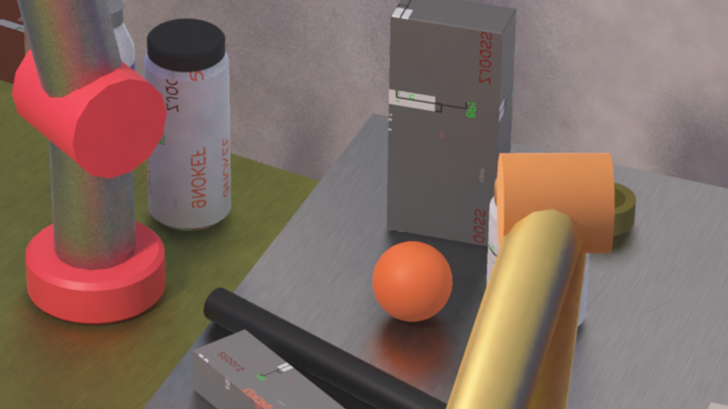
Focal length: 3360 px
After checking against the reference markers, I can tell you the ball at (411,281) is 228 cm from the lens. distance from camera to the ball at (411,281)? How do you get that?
Distance from the camera ≈ 228.0 cm (given)
There's nothing to calculate: the depth is 228.0 cm.
